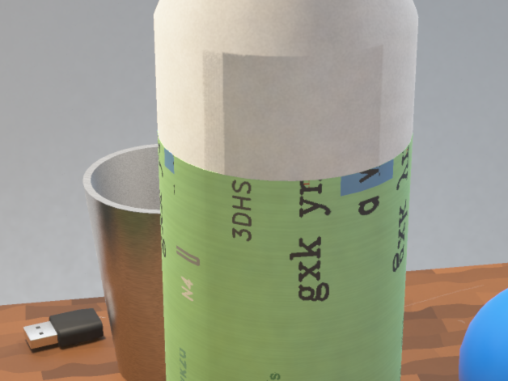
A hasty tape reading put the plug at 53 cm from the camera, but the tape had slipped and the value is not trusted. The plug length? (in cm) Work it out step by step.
Depth ≈ 54.5 cm
Opposite edges: (25, 338), (101, 321)
Size in pixels = √((101 - 25)² + (338 - 321)²) = 78 px
Focal length ≈ 1270 px
Actual size = depth × size in pixels / focal length = 54.5 × 78 / 1270 = 3.3 cm
